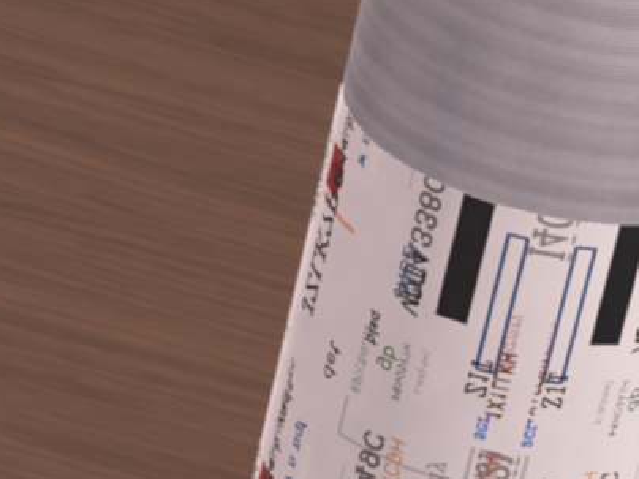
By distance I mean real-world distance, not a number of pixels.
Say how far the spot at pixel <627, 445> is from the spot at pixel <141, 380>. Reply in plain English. It's about 216.3 centimetres.
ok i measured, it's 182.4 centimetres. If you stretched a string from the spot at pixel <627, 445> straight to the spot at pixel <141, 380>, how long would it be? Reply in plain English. It comes to 182.4 centimetres.
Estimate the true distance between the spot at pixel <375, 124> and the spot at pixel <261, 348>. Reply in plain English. It comes to 188.7 centimetres.
